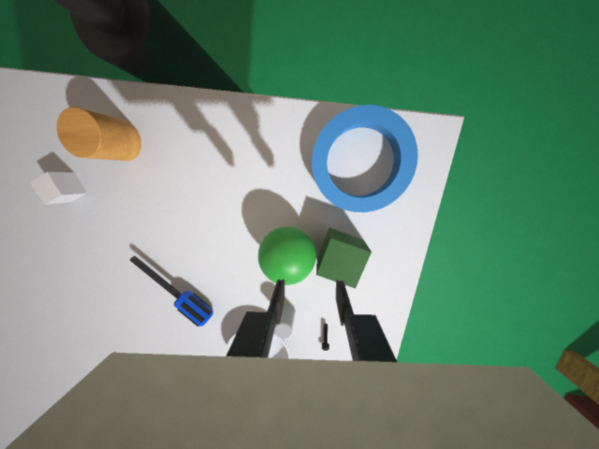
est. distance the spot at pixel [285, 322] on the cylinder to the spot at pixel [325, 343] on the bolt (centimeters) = 7.9
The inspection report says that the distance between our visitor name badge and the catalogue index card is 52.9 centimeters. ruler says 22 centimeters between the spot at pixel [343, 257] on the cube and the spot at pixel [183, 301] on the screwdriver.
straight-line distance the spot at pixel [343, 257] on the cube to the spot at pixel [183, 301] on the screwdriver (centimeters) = 22
